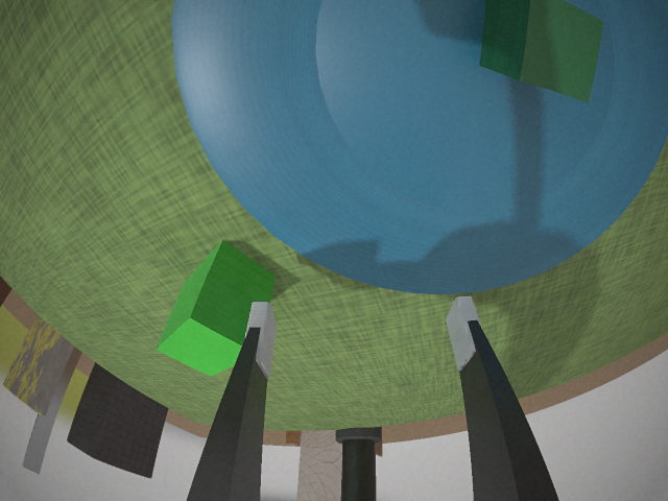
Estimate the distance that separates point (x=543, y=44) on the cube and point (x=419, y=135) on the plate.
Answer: 6.8 cm.
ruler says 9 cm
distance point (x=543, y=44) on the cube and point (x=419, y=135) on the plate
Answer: 9 cm.
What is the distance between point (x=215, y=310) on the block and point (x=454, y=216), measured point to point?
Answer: 17.9 cm.
